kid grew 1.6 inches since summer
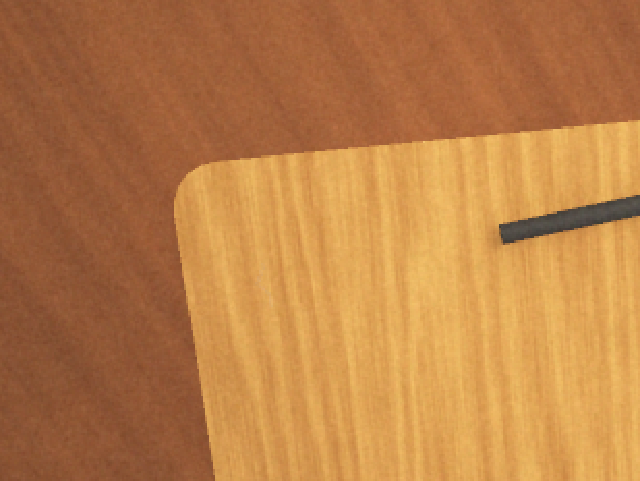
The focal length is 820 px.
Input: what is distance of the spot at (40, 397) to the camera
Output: 7.8 inches
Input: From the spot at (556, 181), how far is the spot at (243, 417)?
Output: 3.5 inches
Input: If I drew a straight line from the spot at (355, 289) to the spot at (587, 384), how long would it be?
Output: 2.3 inches
